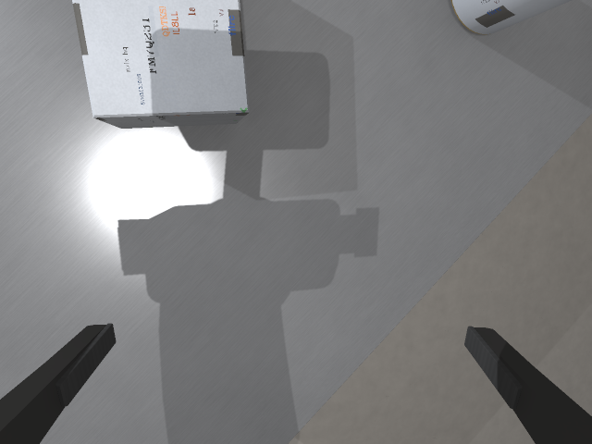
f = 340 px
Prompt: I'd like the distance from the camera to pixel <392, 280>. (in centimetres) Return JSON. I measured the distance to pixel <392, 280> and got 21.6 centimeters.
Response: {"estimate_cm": 21.6}

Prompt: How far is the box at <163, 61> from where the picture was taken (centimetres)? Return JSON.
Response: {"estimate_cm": 11.7}

